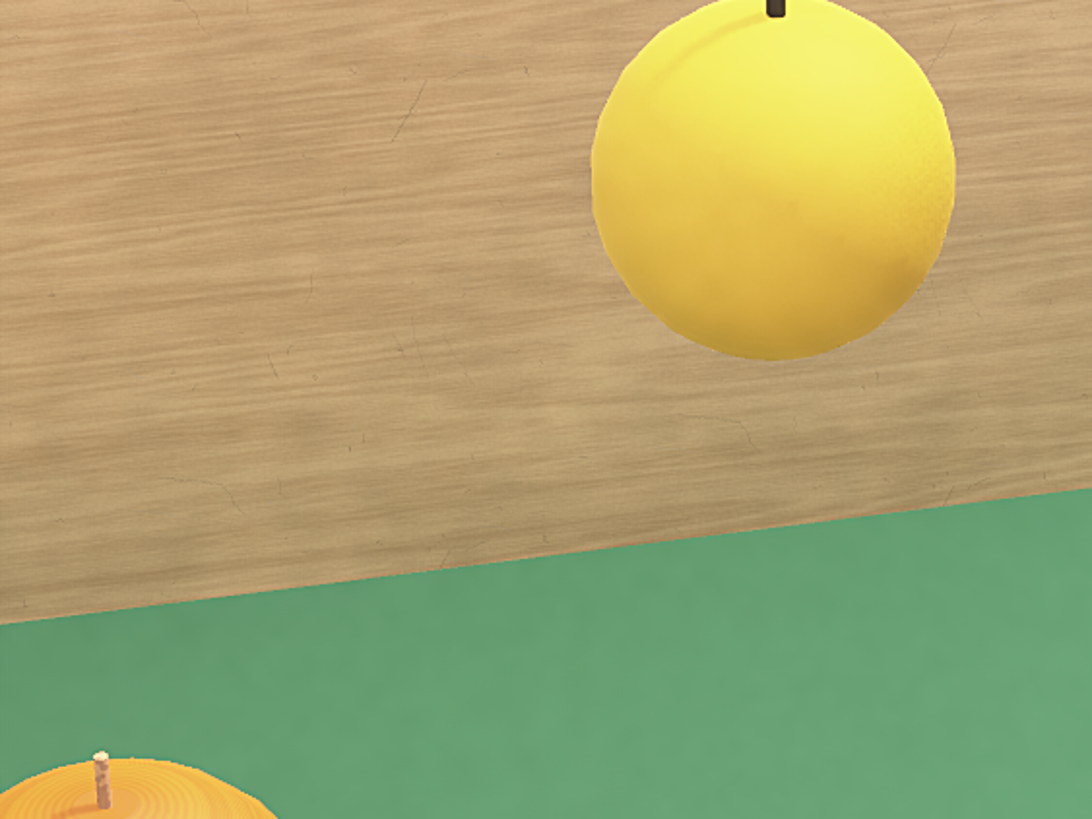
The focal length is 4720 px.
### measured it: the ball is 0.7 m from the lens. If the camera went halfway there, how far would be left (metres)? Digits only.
0.35

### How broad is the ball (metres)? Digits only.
0.055

